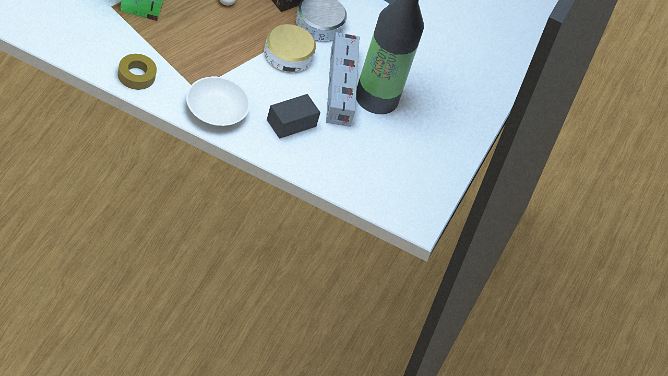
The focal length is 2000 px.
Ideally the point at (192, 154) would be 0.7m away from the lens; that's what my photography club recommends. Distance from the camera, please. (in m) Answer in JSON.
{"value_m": 4.42}
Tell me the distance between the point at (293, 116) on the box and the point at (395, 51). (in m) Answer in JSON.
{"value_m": 0.2}
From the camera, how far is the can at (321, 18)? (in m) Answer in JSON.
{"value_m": 3.43}
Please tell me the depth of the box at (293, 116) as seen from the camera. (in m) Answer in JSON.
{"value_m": 3.27}
